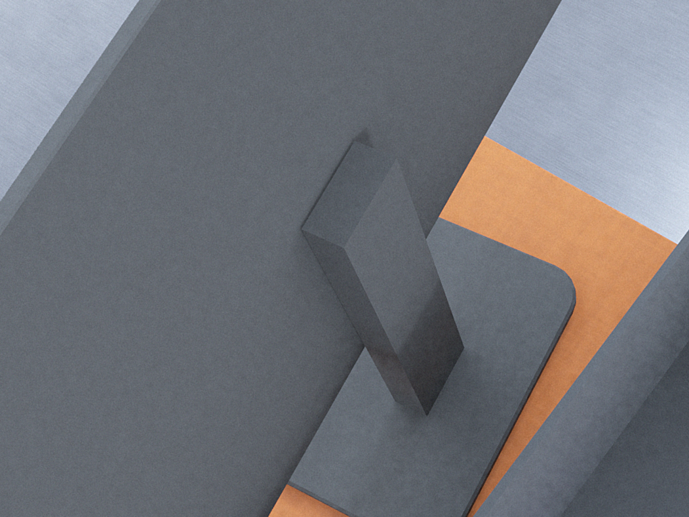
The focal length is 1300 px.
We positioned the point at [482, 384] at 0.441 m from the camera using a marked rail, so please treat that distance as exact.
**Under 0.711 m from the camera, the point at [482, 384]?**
yep

